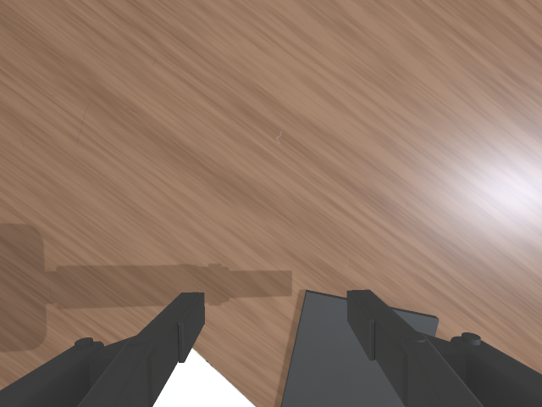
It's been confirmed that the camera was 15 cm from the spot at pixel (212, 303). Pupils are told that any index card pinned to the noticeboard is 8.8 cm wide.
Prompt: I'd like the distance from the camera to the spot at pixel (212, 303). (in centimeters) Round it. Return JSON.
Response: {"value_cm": 15}

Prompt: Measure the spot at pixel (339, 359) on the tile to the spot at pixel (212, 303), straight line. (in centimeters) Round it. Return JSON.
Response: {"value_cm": 7}

